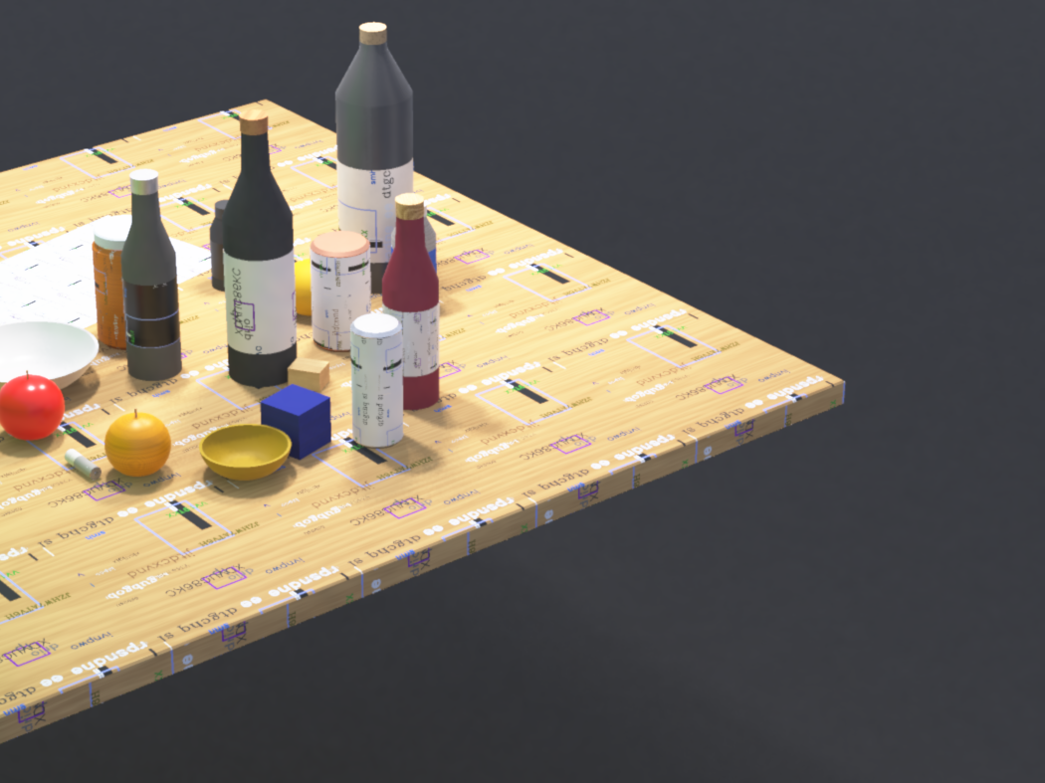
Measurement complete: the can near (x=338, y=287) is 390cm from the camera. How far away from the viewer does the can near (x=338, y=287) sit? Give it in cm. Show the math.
Distance from the camera ≈ 390.0 cm, as given
Answer: 390.0 cm
